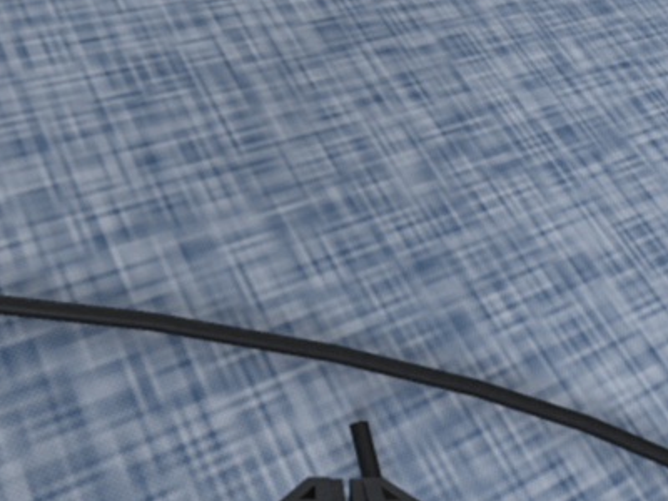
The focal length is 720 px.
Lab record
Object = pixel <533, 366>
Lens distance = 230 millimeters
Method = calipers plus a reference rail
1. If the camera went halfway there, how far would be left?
115 millimeters
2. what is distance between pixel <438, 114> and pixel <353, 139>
around 38 millimeters
